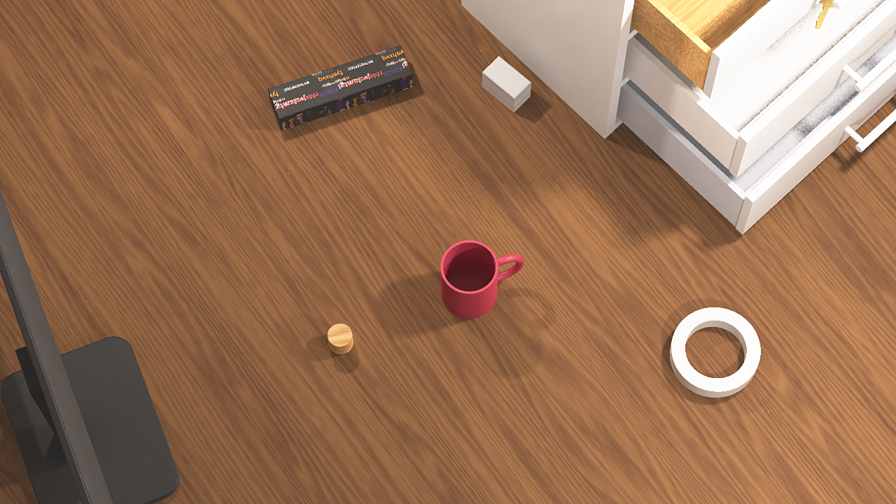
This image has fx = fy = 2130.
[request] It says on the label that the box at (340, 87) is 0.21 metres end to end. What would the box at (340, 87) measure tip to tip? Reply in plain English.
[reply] The true length of the box at (340, 87), not its pixel size, is 0.21 metres.
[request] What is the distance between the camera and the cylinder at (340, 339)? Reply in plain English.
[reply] Relative to the camera, the cylinder at (340, 339) sits at a depth of 3.01 metres.
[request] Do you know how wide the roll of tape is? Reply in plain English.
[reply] In reality, the roll of tape is 0.12 metres wide.
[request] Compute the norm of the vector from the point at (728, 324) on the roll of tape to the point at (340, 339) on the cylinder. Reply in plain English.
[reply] The direct distance between the point at (728, 324) on the roll of tape and the point at (340, 339) on the cylinder works out to 0.55 metres.
